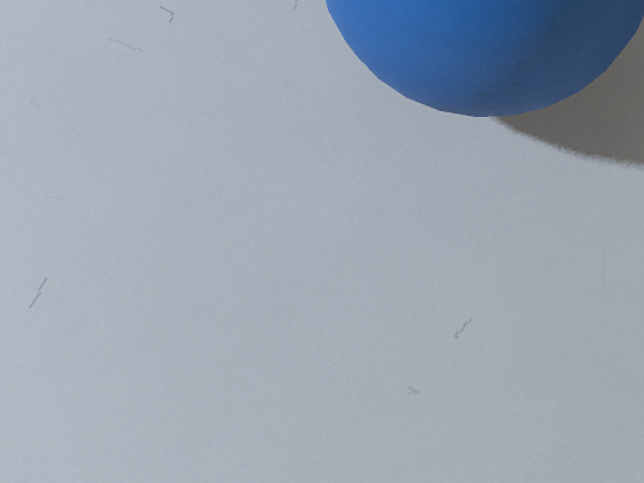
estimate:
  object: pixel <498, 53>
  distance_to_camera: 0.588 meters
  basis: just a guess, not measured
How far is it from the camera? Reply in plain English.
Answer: Measured from the camera, pixel <498, 53> is 0.357 meters away.
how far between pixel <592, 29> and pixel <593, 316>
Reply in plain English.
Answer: Pixel <592, 29> and pixel <593, 316> are 0.051 meters apart.
